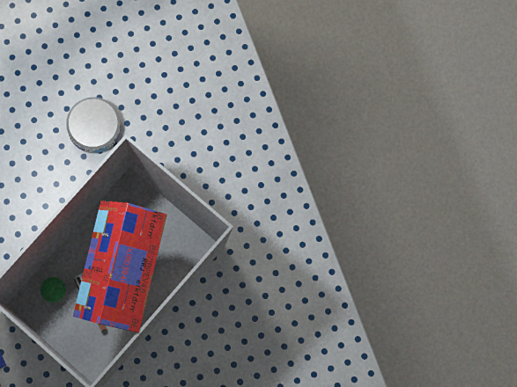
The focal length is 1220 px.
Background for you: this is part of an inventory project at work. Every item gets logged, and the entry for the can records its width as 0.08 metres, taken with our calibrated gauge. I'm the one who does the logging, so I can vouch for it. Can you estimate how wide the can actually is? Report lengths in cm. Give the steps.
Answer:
True size = 8.0 cm (as stated)
No estimate is needed, so the answer is 8.0 cm.
